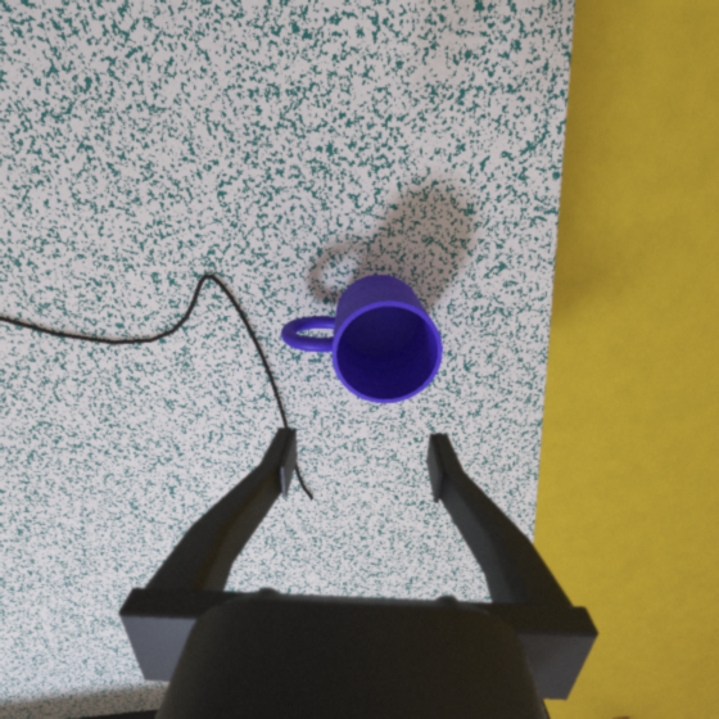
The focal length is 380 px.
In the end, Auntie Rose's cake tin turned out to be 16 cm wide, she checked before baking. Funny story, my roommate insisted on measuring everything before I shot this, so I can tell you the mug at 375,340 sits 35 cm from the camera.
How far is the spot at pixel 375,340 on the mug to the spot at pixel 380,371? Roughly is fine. 4 cm
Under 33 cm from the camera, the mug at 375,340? no
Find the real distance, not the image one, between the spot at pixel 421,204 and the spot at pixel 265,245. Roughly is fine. 13 cm
